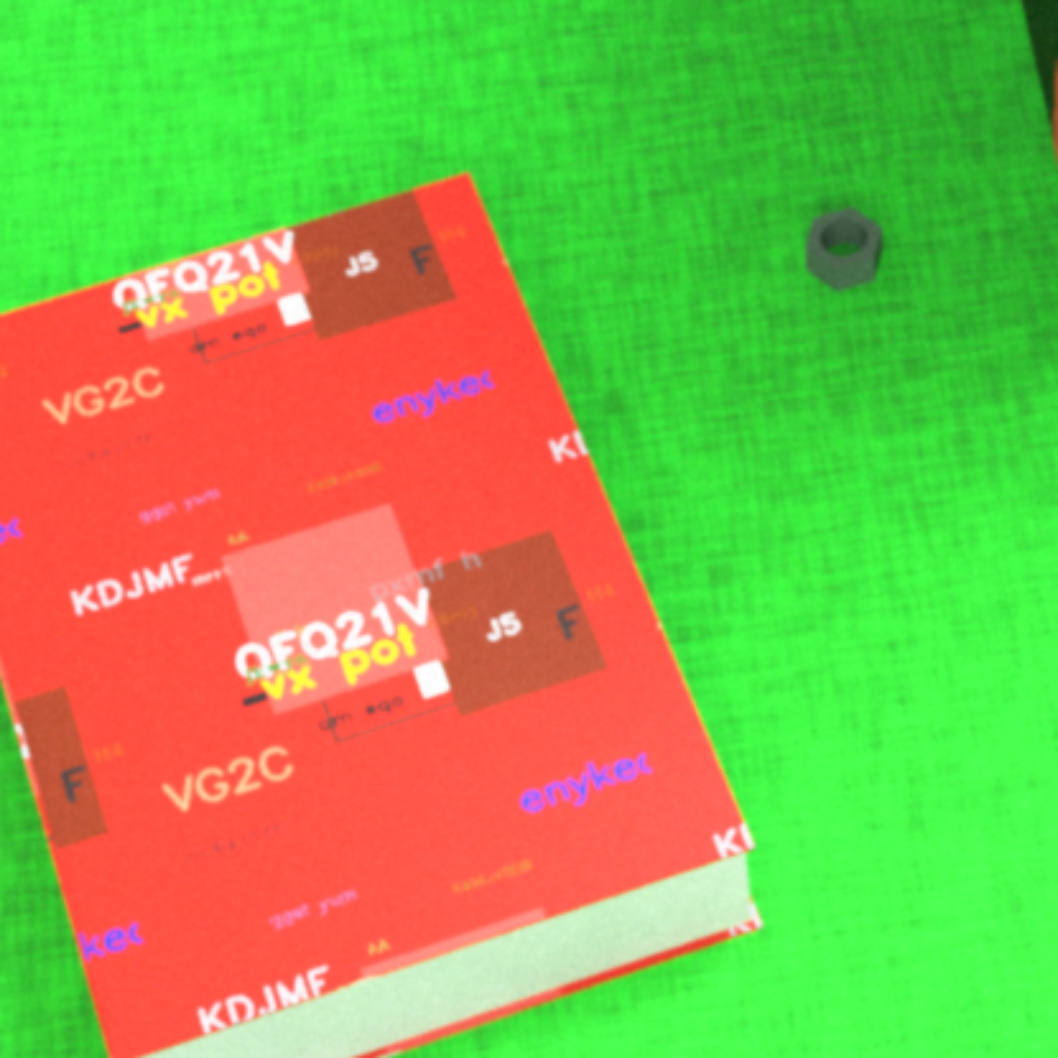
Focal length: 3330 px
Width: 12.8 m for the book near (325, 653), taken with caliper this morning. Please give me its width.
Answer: Roughly 12.8 cm. The 12.8 m figure must have the wrong number or unit.
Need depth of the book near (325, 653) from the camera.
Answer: I'd say 67.3 cm.
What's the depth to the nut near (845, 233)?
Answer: 76.5 cm.
